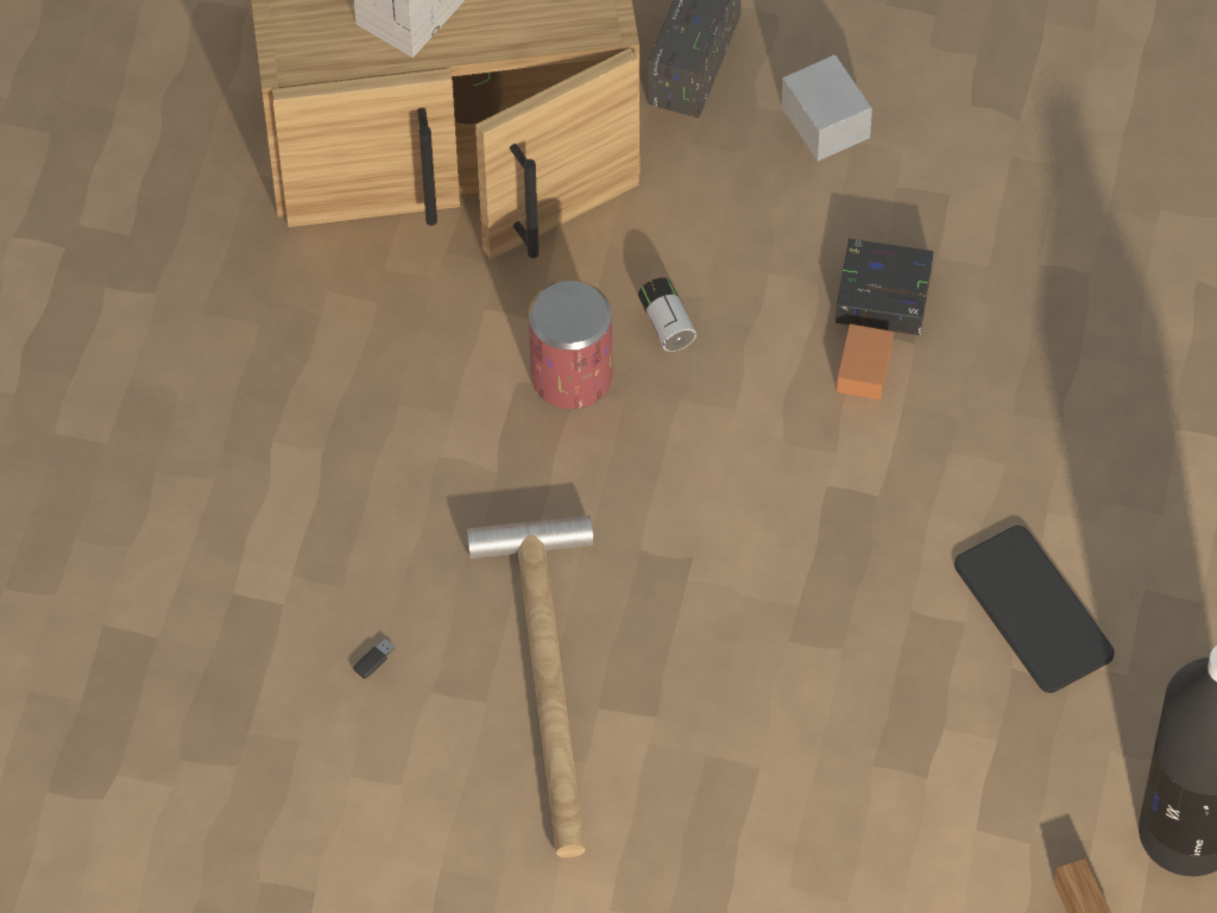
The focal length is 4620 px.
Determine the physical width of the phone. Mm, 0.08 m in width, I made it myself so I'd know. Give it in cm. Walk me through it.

Actual size: about 8.0 cm (given)
Answer: 8.0 cm
